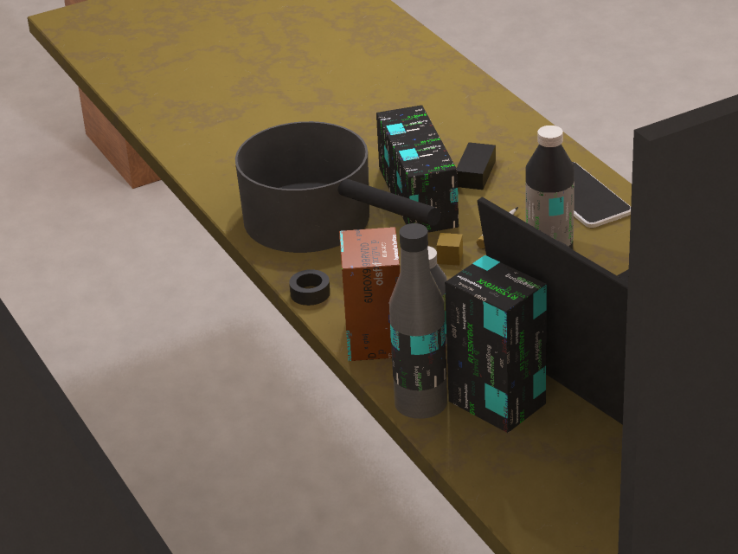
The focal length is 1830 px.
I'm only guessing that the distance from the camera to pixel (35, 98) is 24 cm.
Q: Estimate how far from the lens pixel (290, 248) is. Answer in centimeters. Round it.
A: 232 cm
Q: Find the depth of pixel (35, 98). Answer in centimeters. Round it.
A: 456 cm
